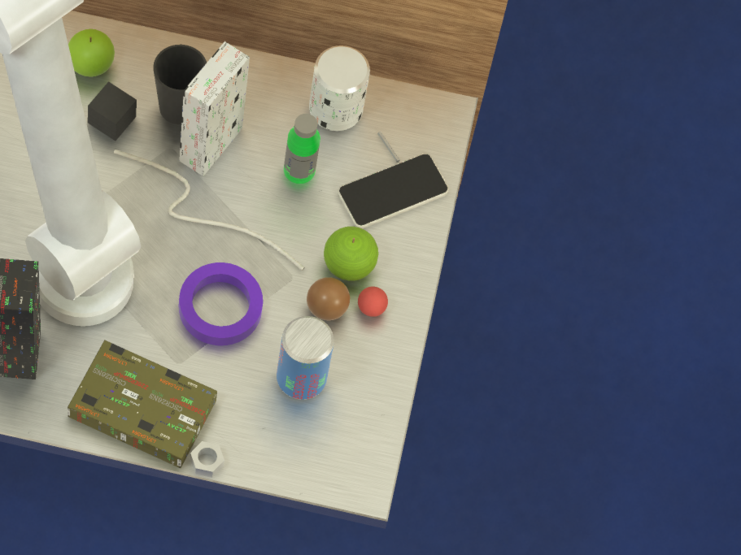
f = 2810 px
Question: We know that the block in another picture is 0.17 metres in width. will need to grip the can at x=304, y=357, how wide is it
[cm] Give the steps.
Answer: Distance: about 354.9 cm
Opposite edges: (280, 353), (329, 361)
Size in the image = sqrt((329 - 280)^2 + (361 - 353)^2) = 50 px
Actual size = distance * size in the image / focal length = 354.9 * 50 / 2810 = 6.3 cm
